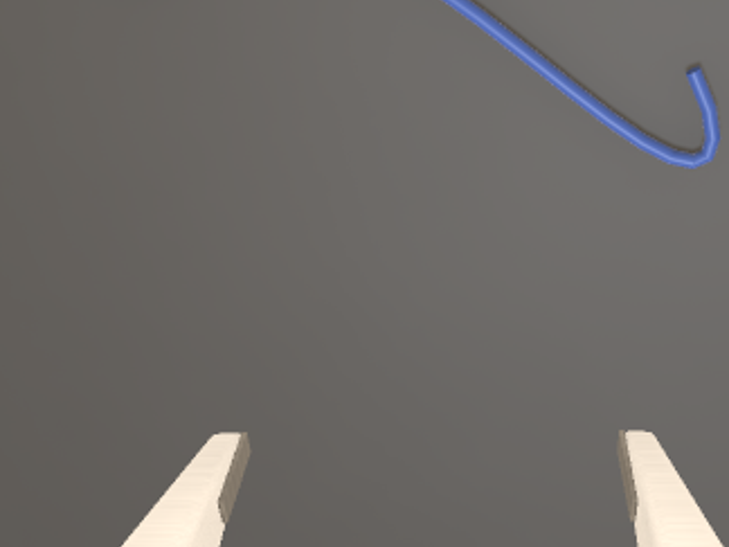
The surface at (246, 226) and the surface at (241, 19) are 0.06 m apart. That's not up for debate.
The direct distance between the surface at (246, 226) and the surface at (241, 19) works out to 0.06 m.
